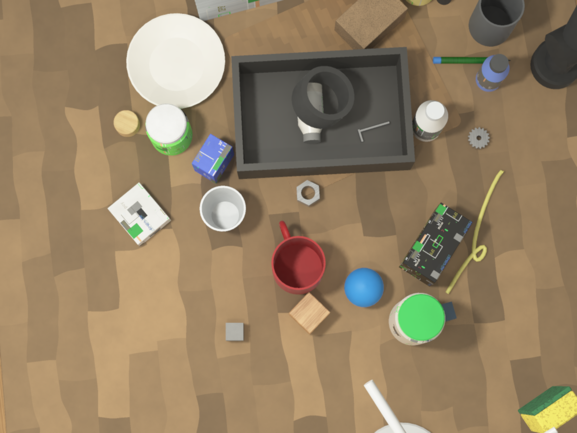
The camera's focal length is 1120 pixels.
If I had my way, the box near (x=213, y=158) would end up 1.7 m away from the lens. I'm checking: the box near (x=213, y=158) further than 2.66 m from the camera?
no
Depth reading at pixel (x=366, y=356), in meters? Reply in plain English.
The camera is 1.9 m from pixel (x=366, y=356).
